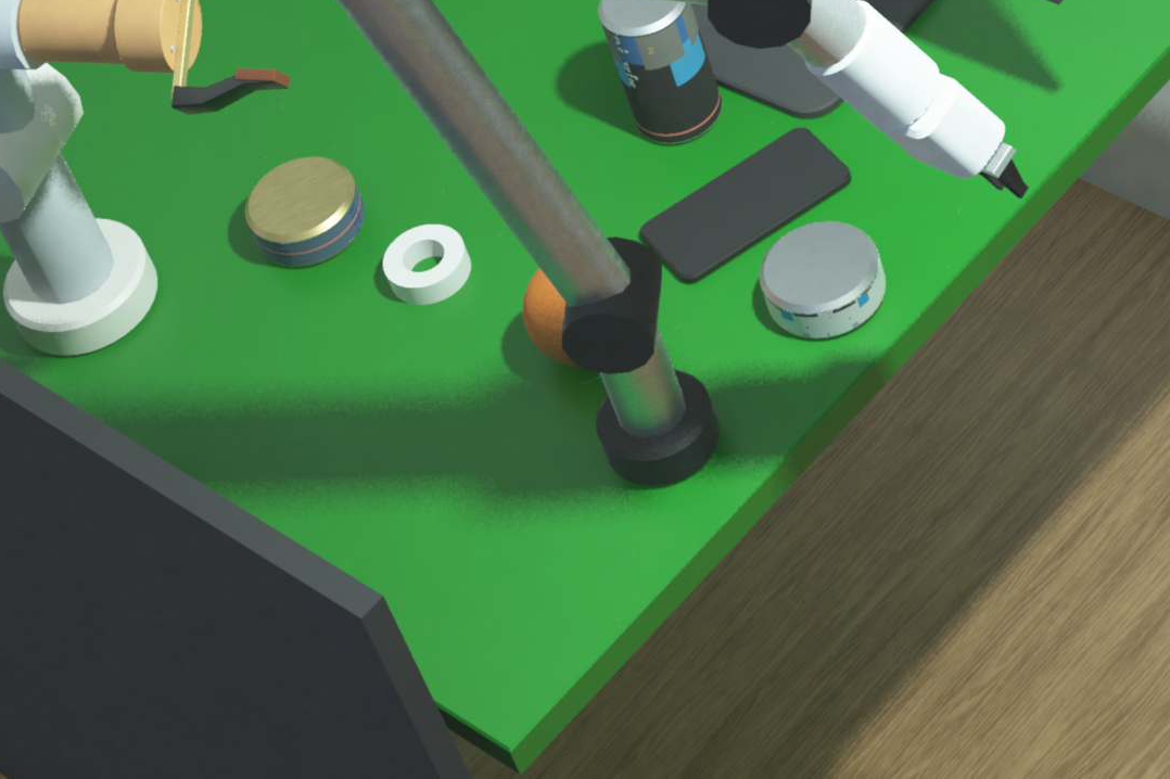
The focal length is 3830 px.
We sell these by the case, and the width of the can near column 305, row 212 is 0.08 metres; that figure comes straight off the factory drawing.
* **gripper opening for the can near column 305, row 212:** 0.08 metres.
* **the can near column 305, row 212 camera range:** 2.67 metres.
